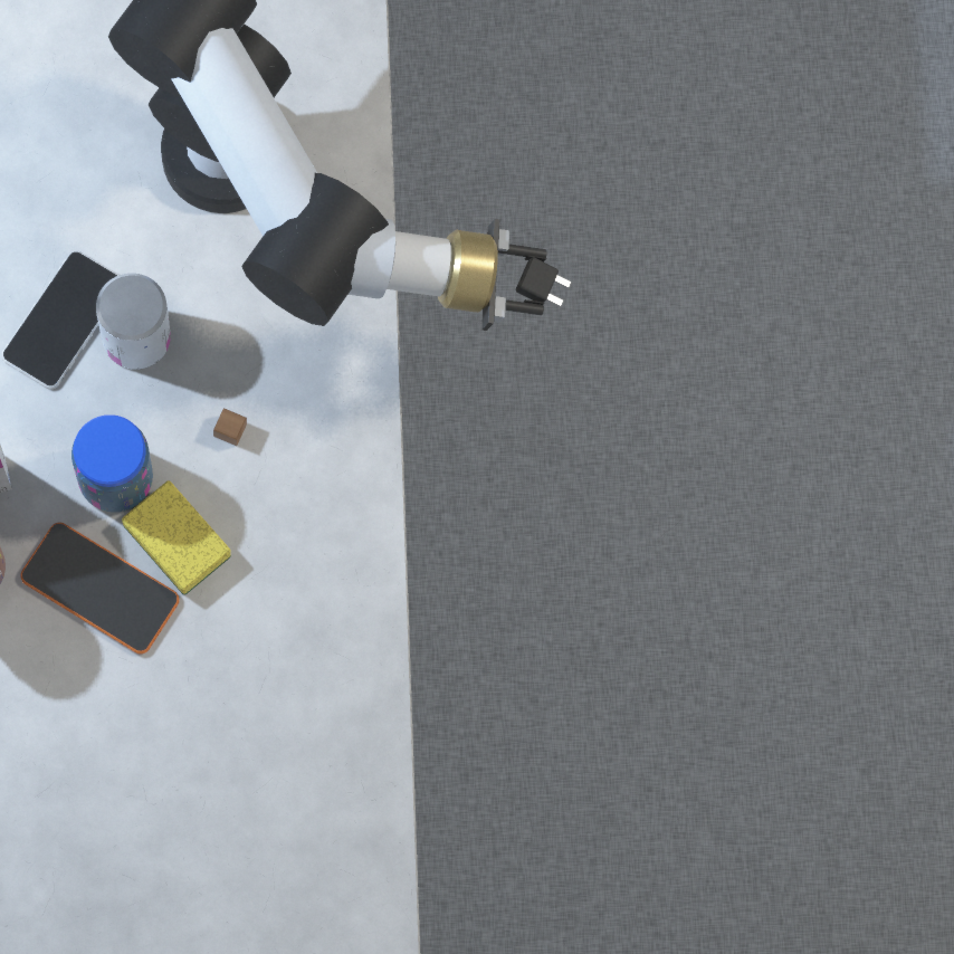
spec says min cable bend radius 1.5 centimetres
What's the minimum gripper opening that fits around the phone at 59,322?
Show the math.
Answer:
Distance from the camera ~ 286.9 cm
Opposite edges: (36, 302), (89, 337)
Apparent size = sqrt((89 - 36)**2 + (337 - 302)**2) = 64 px
Focal length ~ 2650 px
Actual size = distance from the camera * apparent size / focal length = 286.9 * 64 / 2650 = 6.9 cm
